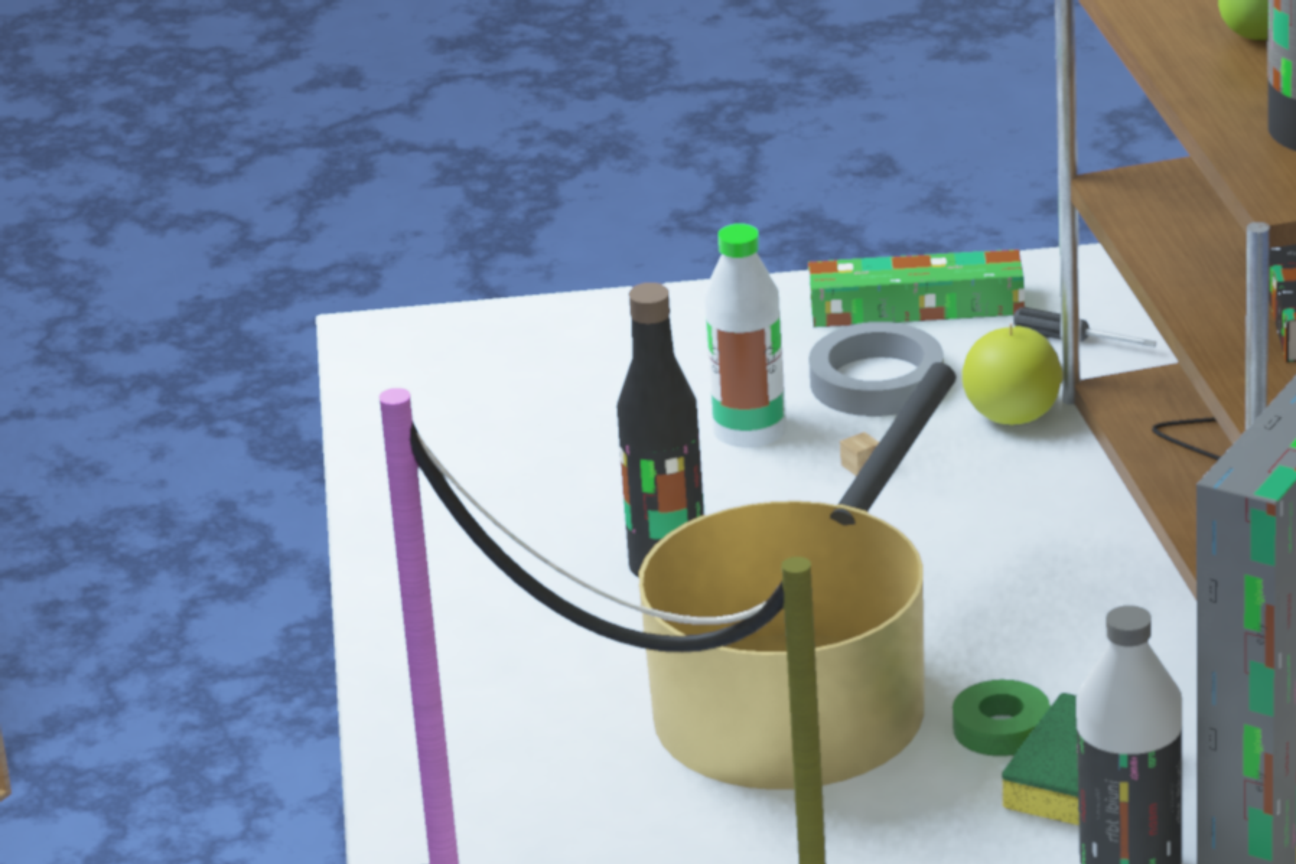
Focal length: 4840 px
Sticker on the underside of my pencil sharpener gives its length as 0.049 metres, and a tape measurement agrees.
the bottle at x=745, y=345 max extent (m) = 0.18
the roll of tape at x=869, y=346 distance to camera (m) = 3.85
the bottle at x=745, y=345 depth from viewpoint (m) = 3.7
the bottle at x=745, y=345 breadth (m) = 0.06
